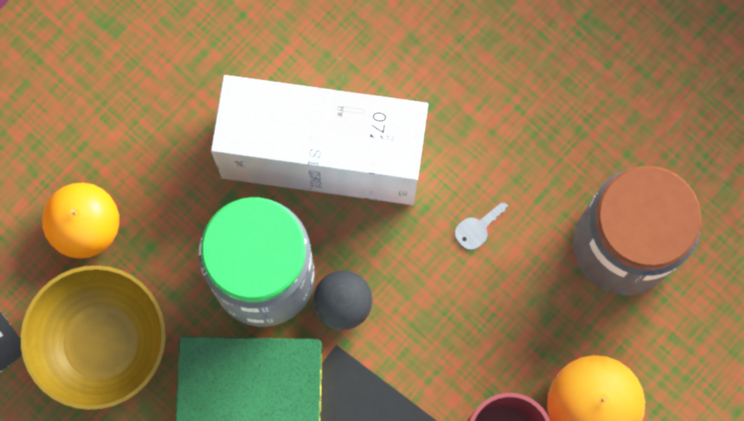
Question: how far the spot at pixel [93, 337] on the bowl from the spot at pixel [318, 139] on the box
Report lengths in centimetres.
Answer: 25.4 centimetres.

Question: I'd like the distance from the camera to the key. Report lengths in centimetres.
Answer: 133.3 centimetres.

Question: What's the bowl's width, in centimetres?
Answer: 11.3 centimetres.

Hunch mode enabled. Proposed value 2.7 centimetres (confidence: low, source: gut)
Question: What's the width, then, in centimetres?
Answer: 11.3 centimetres.

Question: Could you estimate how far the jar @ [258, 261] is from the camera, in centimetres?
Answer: 119.1 centimetres.

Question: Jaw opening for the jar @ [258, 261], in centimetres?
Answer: 8.1 centimetres.

